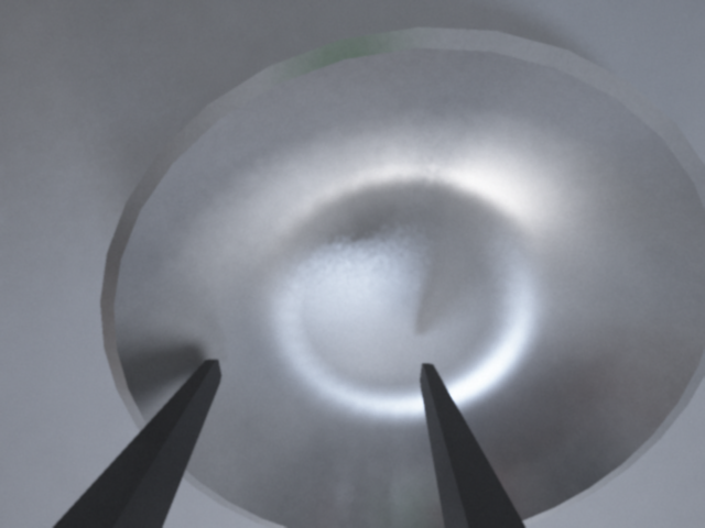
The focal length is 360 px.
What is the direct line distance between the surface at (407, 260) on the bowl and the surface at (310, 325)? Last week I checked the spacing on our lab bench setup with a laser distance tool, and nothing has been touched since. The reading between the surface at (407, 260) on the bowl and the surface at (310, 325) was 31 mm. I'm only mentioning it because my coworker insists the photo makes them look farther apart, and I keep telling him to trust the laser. 31 mm.
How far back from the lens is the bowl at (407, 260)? Approximately 88 mm.
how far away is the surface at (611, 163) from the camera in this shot Approximately 62 mm.
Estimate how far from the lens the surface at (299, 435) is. Approximately 102 mm.
